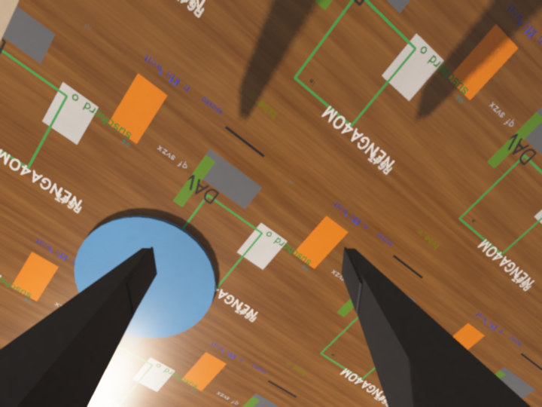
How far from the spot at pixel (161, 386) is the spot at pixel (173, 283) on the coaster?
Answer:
107 mm
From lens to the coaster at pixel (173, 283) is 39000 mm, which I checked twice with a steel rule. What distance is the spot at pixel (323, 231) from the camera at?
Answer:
223 mm
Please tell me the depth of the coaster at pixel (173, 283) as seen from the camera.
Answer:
About 230 mm, going by the photo. Is 39000 mm a typo?
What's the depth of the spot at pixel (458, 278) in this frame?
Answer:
237 mm
